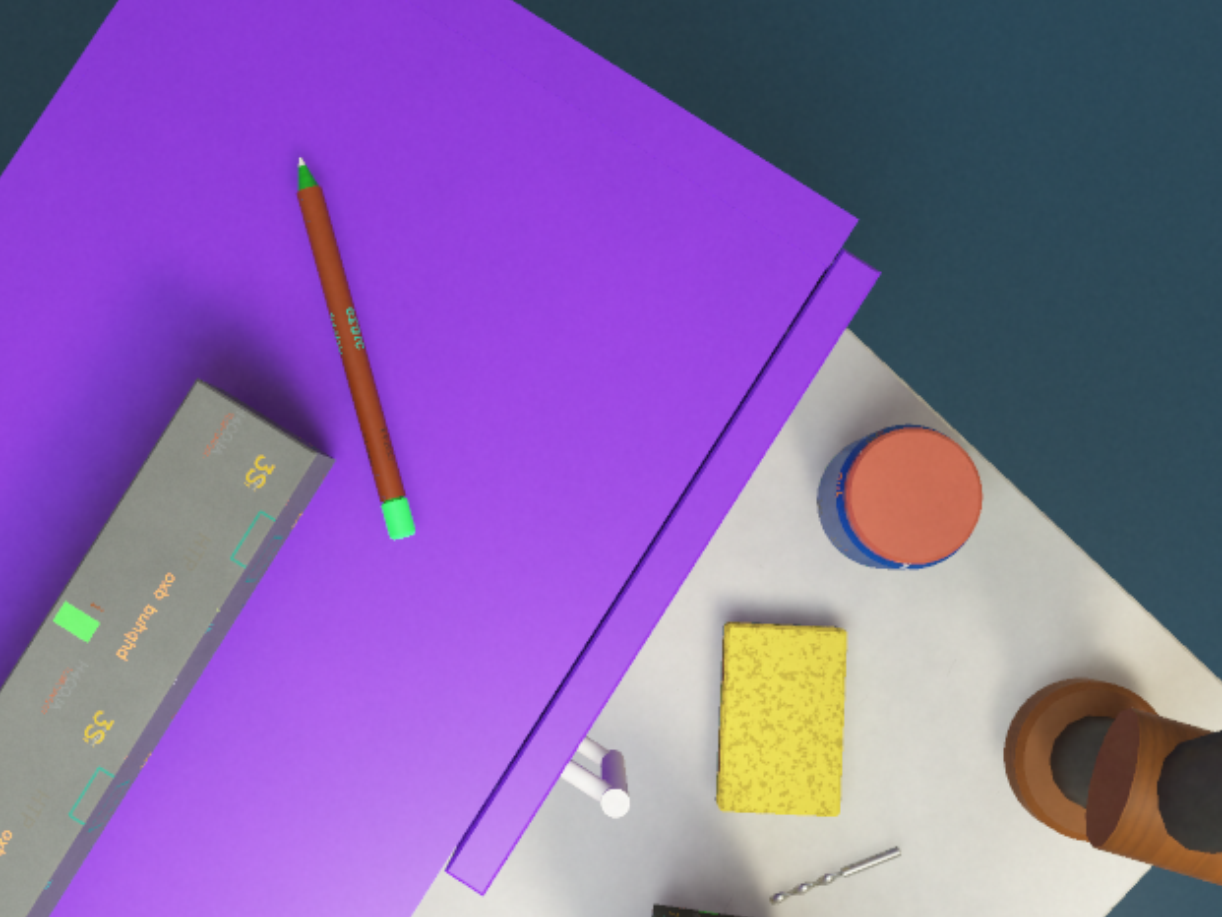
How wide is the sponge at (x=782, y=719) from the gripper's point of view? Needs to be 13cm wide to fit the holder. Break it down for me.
Depth: about 100.6 cm
Opposite edges: (721, 716), (843, 722)
Span in pixels = sqrt((843 - 721)^2 + (722 - 716)^2) = 122 px
Focal length: about 1910 px
Actual span = depth * span in pixels / focal length = 100.6 * 122 / 1910 = 6.4 cm
